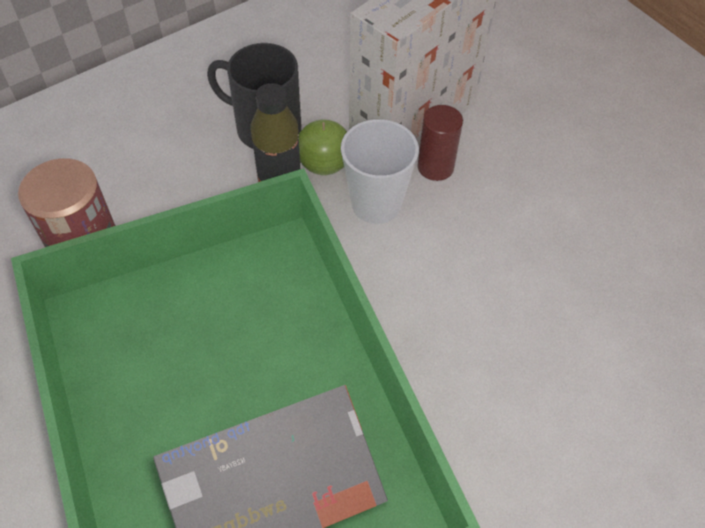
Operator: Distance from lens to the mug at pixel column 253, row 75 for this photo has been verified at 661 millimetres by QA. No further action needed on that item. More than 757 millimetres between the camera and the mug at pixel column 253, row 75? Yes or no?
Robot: No.
